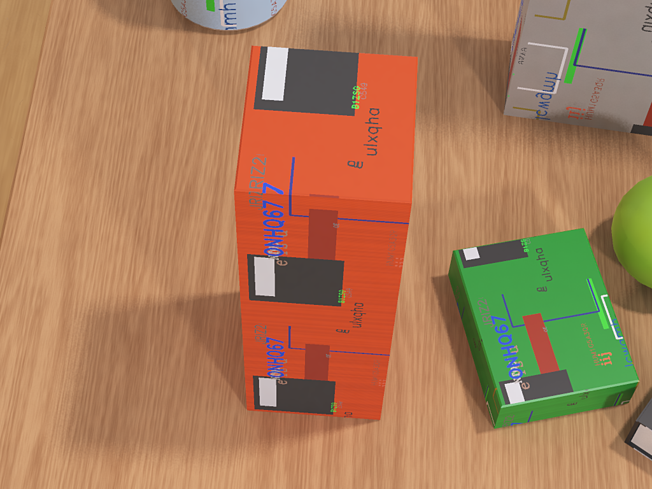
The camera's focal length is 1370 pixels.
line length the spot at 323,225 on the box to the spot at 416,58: 0.078 m
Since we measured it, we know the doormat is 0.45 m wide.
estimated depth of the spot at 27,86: 1.634 m
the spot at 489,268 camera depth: 0.692 m
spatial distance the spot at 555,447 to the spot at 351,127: 0.232 m
